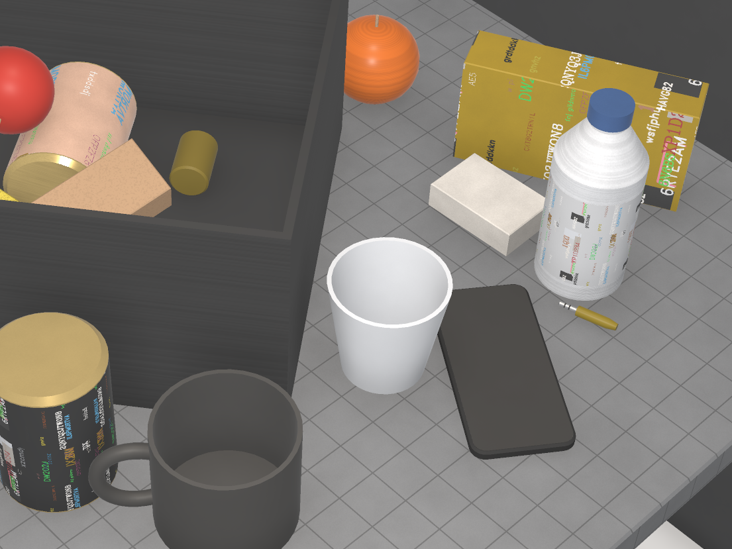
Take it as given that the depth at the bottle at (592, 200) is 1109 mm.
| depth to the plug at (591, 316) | 1158 mm |
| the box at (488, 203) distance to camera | 1210 mm |
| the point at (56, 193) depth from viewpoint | 1116 mm |
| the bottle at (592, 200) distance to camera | 1109 mm |
